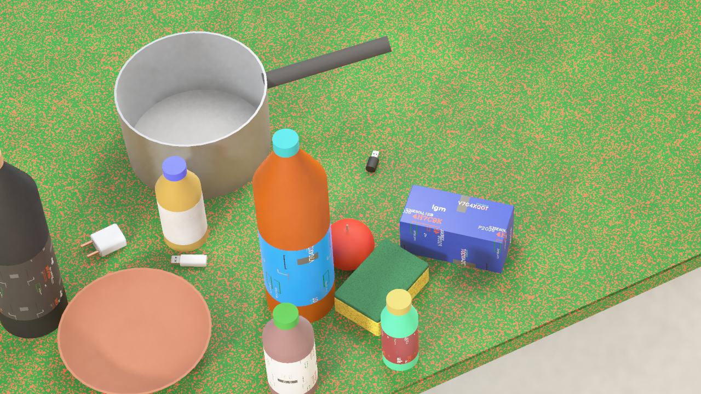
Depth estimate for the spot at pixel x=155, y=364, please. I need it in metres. 2.37
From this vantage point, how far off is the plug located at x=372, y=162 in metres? 2.55
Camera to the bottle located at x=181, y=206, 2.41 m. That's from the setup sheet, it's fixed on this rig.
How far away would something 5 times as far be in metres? 12.05
